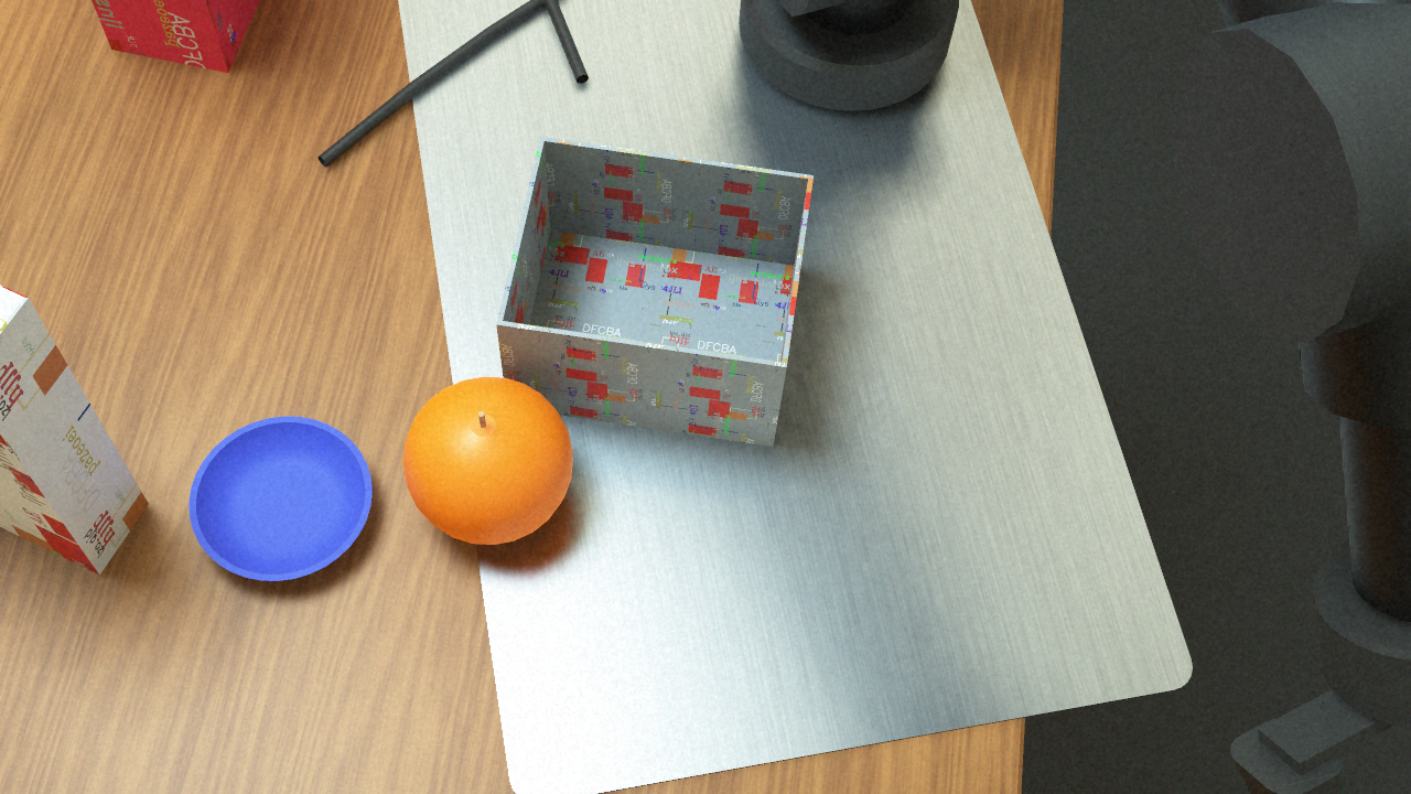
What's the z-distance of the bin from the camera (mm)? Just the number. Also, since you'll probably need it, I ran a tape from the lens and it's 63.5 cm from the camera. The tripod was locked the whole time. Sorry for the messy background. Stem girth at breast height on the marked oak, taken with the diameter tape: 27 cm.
635
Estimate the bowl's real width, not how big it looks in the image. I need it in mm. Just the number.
59
